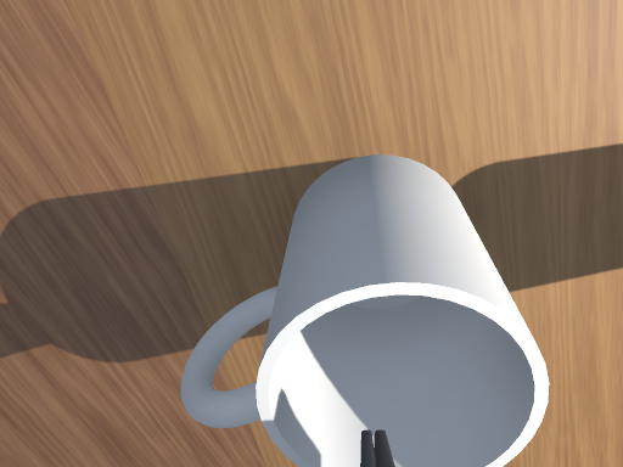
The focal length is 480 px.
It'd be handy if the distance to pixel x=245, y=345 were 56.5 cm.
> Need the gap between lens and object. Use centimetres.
Approx. 21.2 cm
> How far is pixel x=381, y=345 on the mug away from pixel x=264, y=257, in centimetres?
Approx. 5.6 cm
